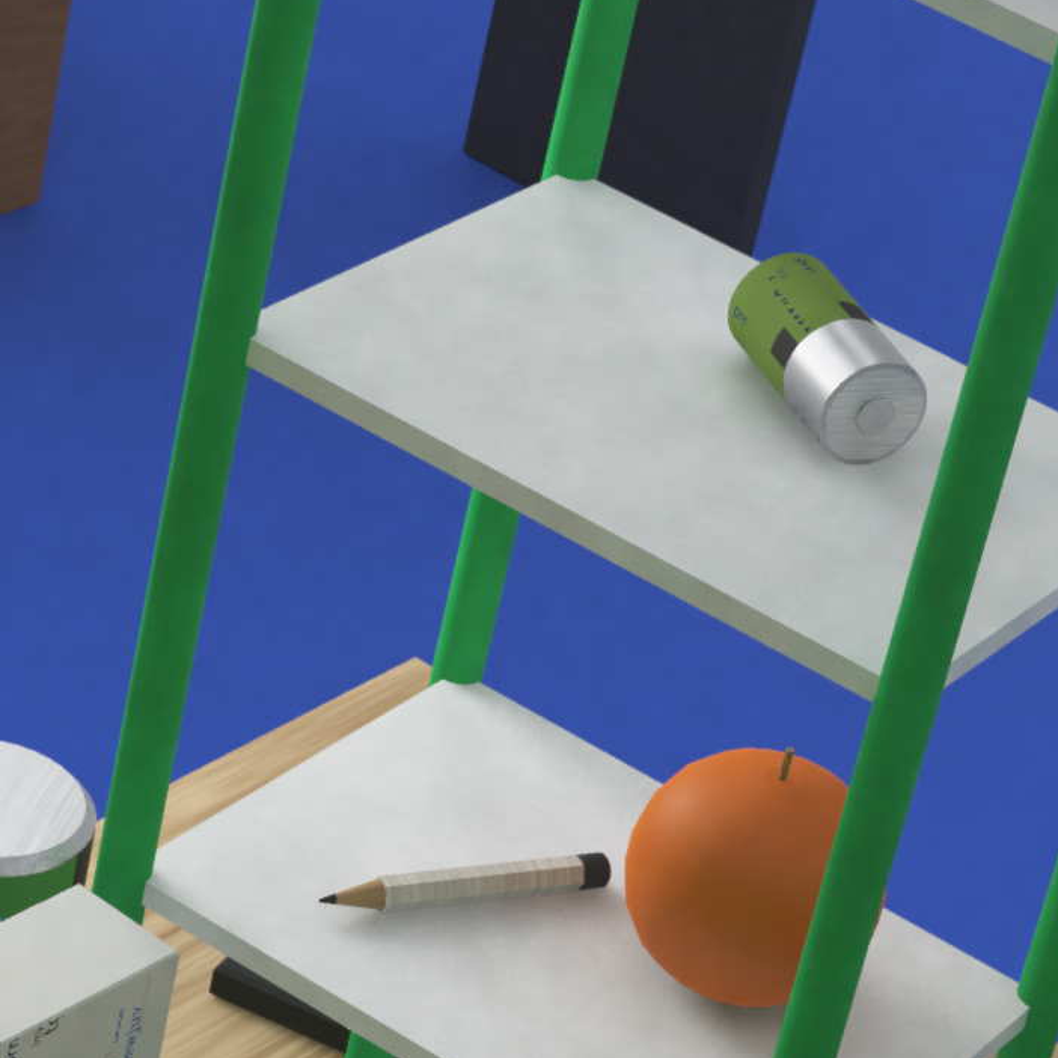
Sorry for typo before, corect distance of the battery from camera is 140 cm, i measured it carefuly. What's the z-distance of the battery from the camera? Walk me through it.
Distance from the camera ≈ 140.0 cm, as given
No estimate is needed, so the answer is 140.0 cm.
